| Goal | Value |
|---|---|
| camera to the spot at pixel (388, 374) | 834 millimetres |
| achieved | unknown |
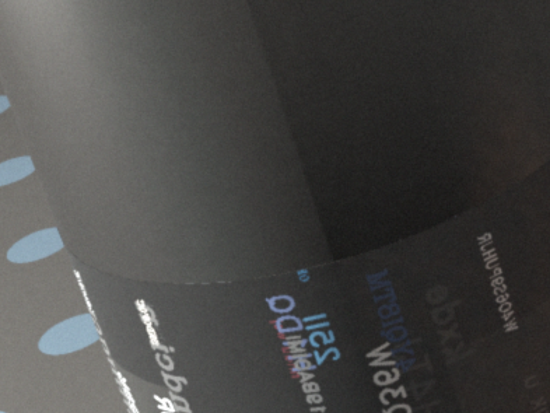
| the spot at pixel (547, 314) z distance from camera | 308 millimetres |
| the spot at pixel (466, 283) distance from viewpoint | 300 millimetres |
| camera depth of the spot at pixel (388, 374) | 303 millimetres |
